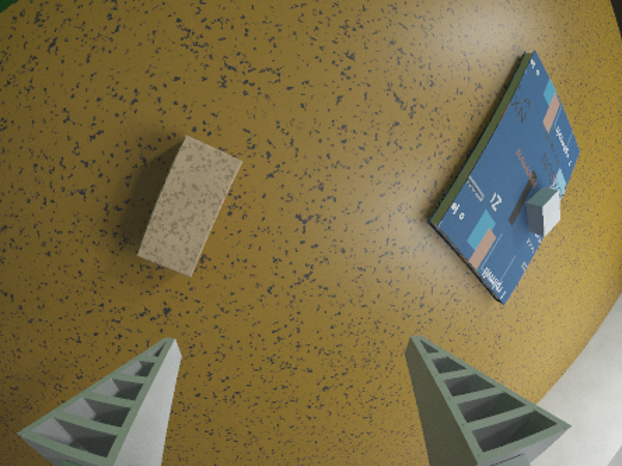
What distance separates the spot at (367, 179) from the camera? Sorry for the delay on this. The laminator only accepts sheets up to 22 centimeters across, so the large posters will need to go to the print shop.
roughly 20 centimeters
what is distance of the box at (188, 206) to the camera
roughly 14 centimeters
